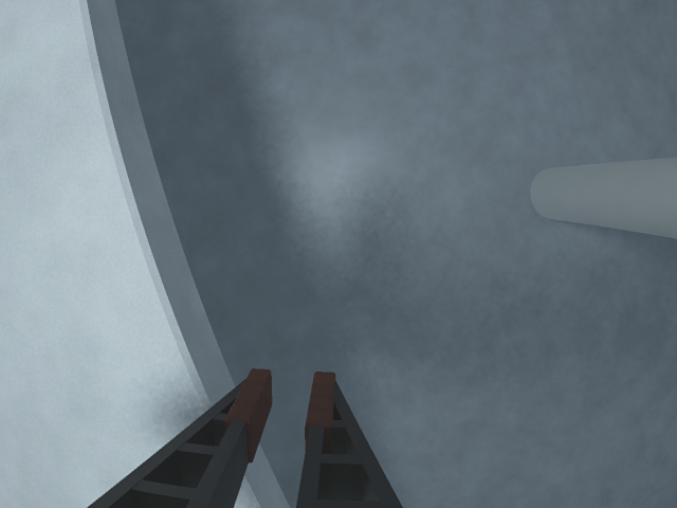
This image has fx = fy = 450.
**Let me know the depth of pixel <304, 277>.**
About 75.5 centimeters

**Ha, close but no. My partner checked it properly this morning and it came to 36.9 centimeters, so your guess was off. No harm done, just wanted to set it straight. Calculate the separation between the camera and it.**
36.9 centimeters

